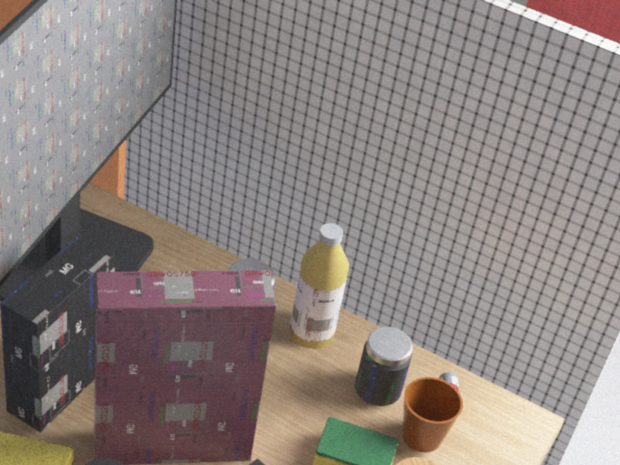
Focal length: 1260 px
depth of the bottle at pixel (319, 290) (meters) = 1.7
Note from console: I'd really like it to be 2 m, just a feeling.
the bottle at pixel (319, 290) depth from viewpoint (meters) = 1.7
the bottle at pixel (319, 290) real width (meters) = 0.06
